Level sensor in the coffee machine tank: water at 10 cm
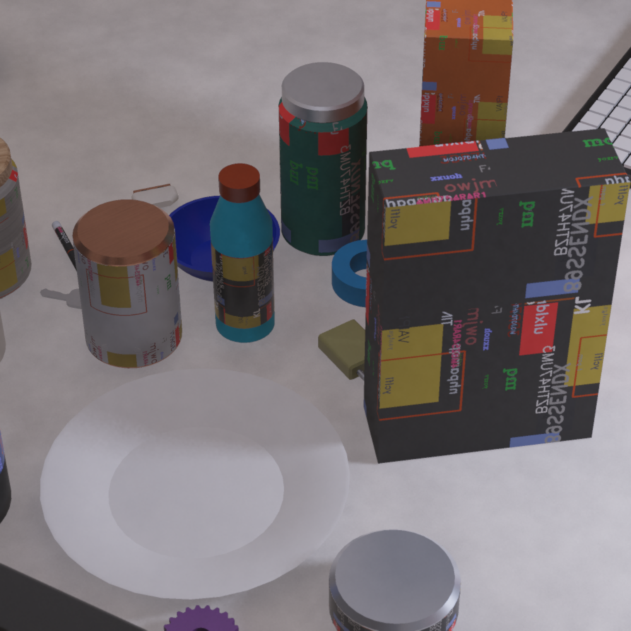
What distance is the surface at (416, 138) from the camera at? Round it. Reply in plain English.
Approximately 152 cm.
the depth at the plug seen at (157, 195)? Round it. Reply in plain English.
It's about 145 cm away.
